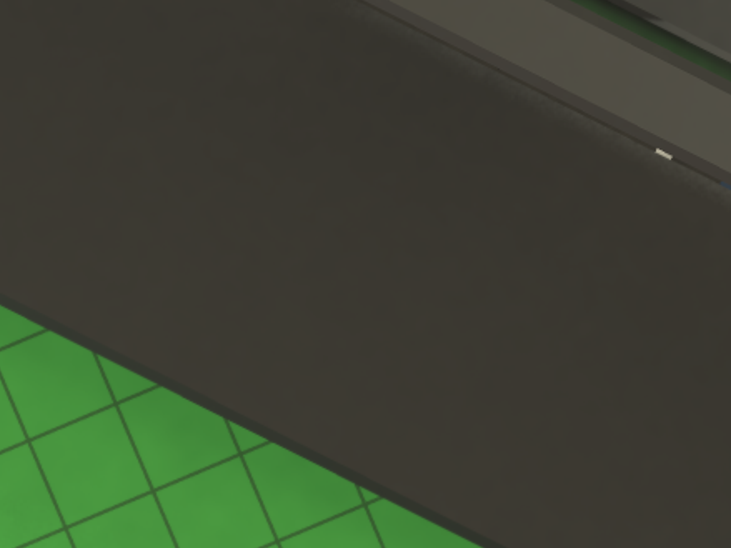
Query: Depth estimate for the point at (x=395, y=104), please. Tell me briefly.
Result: Seen from the camera, the point at (x=395, y=104) lies at a depth of 107.7 centimetres.
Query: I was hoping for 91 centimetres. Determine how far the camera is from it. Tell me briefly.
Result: In camera coordinates, the point at (x=395, y=104) has a depth of 107.7 centimetres.
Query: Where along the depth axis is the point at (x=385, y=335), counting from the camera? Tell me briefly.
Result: Relative to the camera, the point at (x=385, y=335) sits at a depth of 107.9 centimetres.
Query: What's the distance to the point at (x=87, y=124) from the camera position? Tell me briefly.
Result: The point at (x=87, y=124) is at a depth of 107.8 centimetres.
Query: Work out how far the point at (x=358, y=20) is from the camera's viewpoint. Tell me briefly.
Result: The point at (x=358, y=20) sits 107.6 centimetres from the camera.
